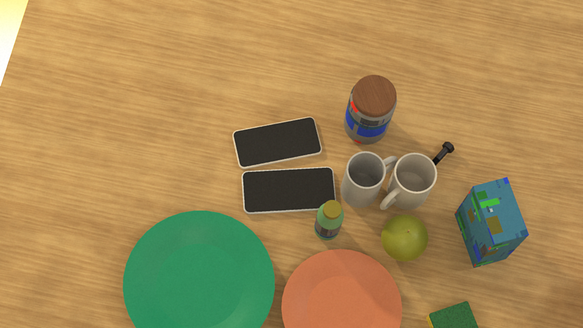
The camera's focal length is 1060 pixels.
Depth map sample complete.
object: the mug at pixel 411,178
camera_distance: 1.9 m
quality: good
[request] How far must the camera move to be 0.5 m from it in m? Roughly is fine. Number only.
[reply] 1.4
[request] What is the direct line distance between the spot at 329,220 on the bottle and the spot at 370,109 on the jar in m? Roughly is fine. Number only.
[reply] 0.2
